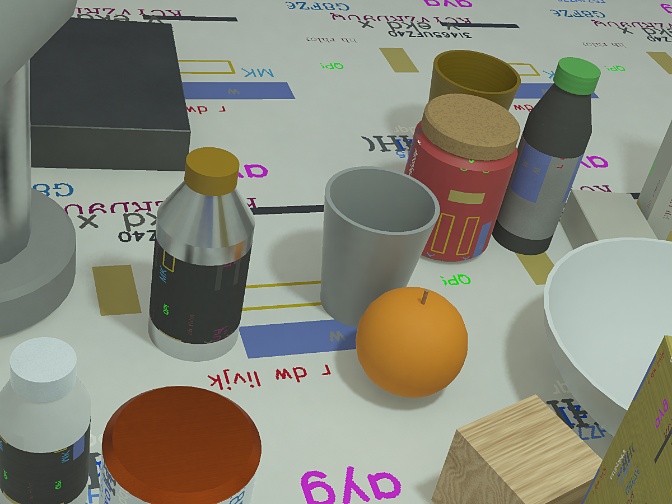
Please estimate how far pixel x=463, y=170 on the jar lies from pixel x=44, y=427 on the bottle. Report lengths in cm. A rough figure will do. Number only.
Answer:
34
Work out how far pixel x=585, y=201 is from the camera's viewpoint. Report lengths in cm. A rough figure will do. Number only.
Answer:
79
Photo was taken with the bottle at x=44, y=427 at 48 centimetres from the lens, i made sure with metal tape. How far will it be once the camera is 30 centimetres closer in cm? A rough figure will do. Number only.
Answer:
18
